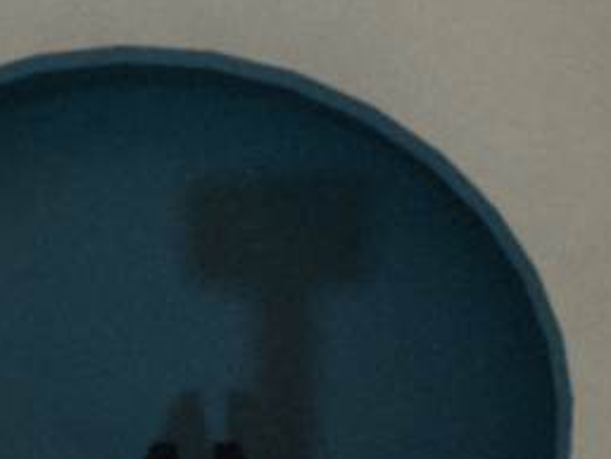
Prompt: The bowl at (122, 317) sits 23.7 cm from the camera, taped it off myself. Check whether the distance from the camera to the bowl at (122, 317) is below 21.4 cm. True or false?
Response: False.

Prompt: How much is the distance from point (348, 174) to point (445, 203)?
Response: Approx. 2.7 cm.

